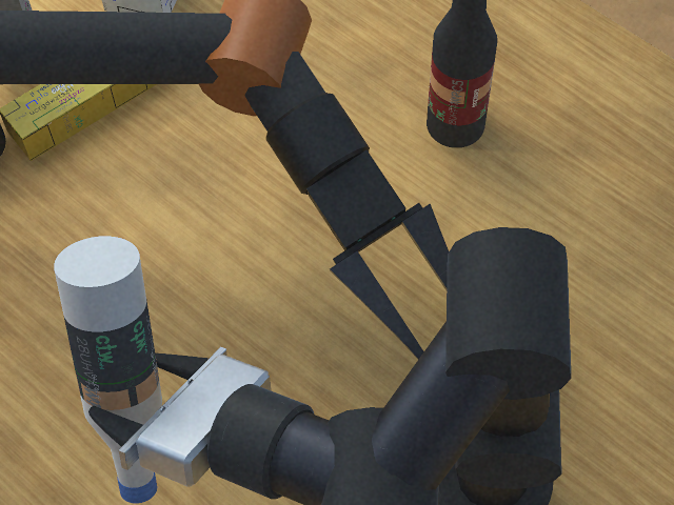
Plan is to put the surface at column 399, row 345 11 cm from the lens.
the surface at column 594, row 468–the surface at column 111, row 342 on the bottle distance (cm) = 47.1
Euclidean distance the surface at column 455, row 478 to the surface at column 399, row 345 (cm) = 15.2
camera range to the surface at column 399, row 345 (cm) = 122
